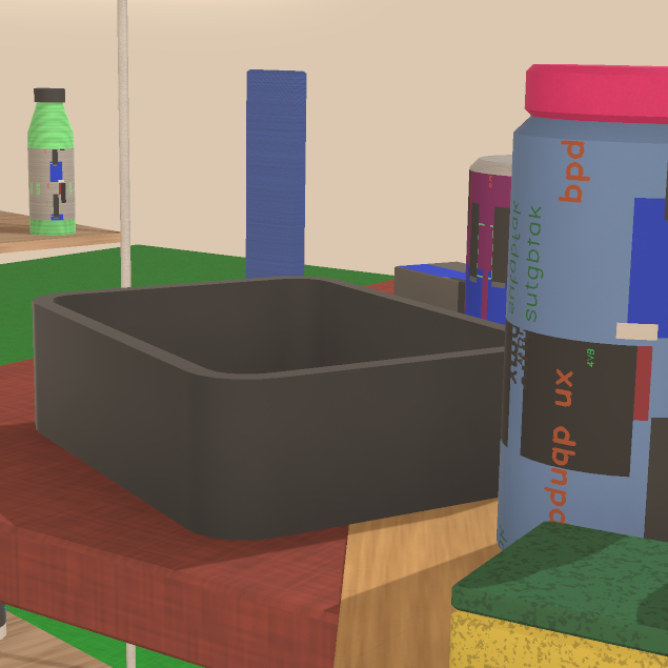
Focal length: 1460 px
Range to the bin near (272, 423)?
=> Around 46.7 cm
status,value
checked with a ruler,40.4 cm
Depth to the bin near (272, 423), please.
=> 40.4 cm
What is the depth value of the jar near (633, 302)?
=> Around 34.8 cm
